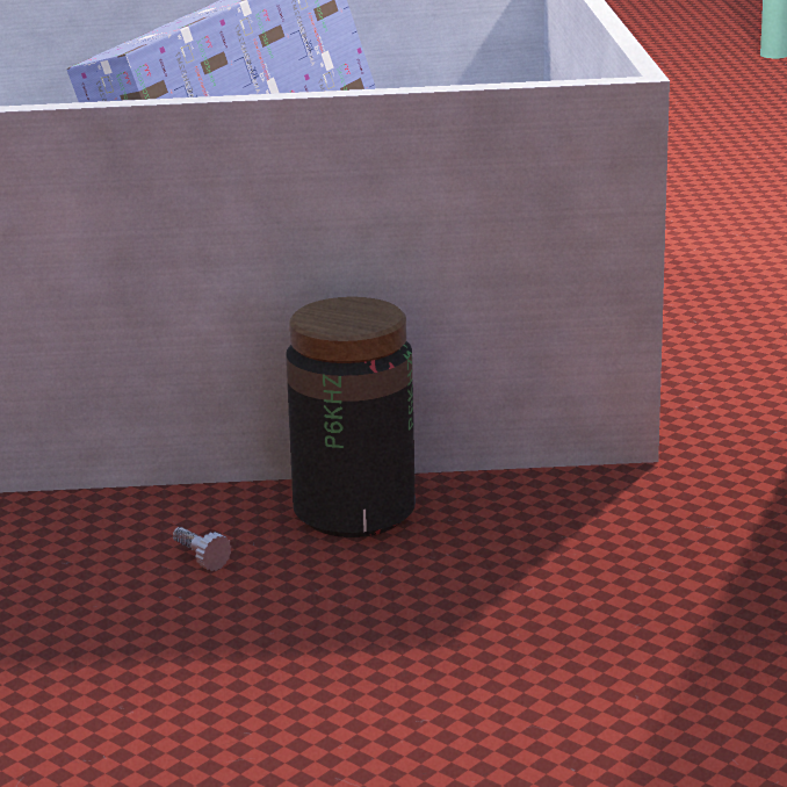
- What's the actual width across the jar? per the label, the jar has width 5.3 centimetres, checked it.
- 5.3 centimetres.
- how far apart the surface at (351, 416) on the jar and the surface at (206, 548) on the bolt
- 8.3 centimetres.
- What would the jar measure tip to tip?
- 10.4 centimetres.
